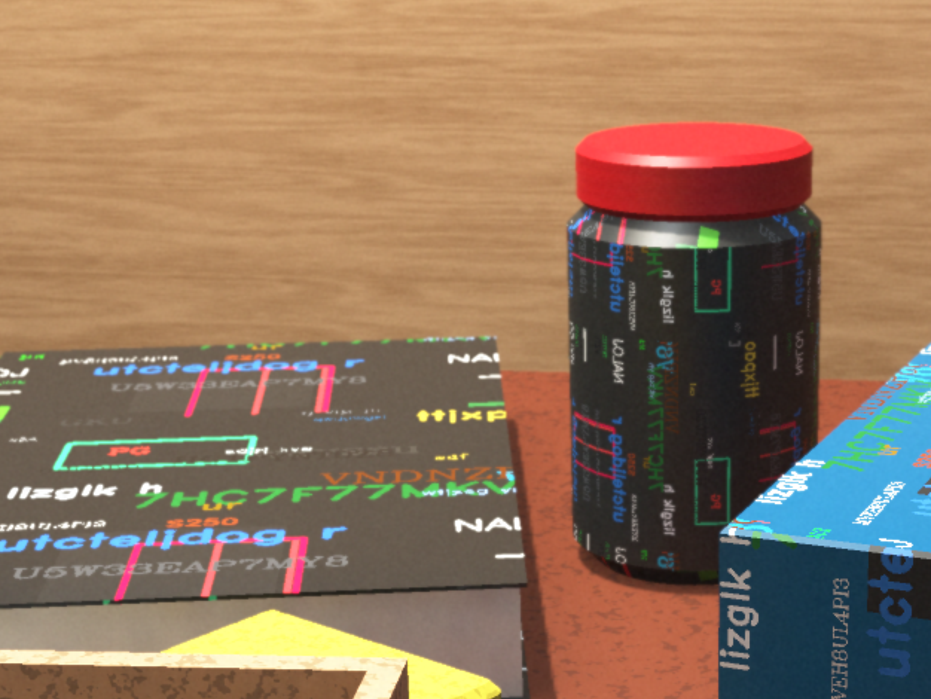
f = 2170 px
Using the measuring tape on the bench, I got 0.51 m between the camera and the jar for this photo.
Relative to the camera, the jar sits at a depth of 0.51 m.
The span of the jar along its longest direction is 0.11 m.
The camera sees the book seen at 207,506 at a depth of 0.51 m.
